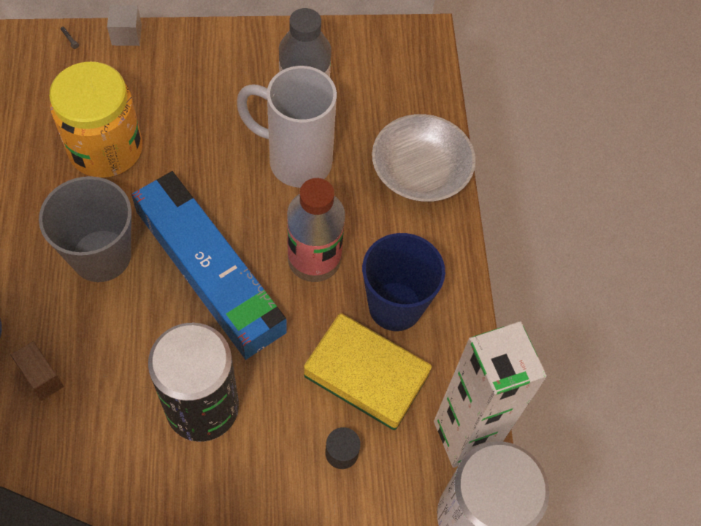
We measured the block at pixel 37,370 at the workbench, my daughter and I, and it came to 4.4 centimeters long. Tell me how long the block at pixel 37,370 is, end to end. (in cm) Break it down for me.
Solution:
Physical size ≈ 4.4 cm (your figure)
Answer: 4.4 cm
